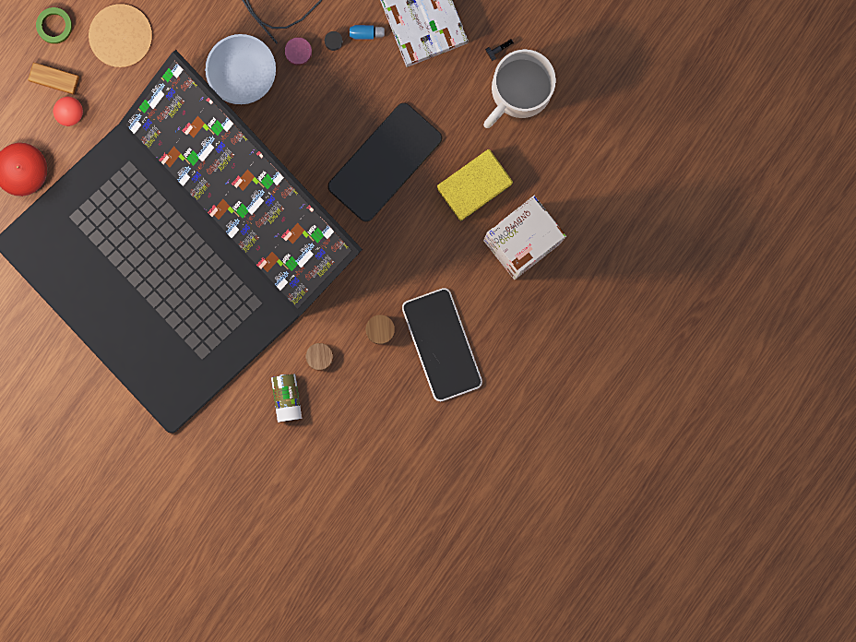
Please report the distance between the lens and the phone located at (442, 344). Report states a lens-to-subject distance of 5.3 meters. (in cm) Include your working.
Depth ≈ 530.0 cm (your figure)
There's nothing to calculate: the depth is 530.0 cm.
